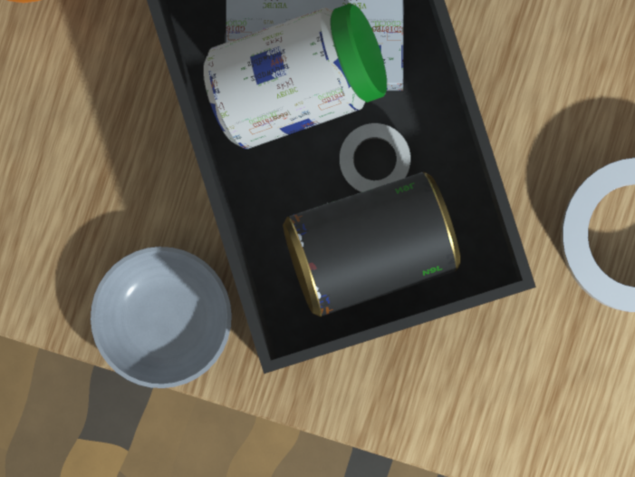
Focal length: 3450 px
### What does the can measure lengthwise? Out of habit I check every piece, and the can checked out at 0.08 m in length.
0.08 m

